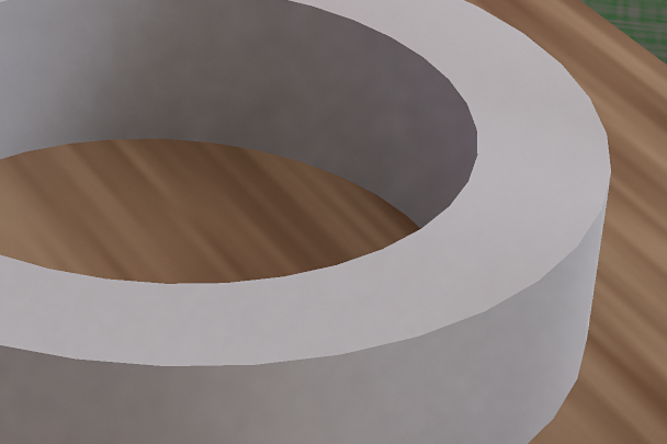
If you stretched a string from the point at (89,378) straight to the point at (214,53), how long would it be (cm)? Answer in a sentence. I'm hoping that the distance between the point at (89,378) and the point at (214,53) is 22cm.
Going straight from the point at (89,378) to the point at (214,53) covers 9cm.
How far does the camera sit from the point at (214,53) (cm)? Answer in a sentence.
The point at (214,53) sits 35cm from the camera.
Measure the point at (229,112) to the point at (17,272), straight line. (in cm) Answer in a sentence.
The distance from the point at (229,112) to the point at (17,272) is 8cm.
